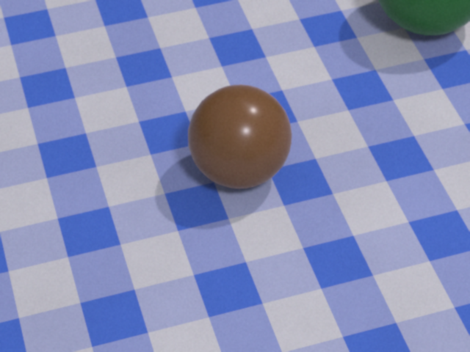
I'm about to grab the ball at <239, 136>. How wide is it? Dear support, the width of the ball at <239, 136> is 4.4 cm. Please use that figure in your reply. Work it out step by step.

Real size = 4.4 cm (from the question)
So the width is 4.4 cm.
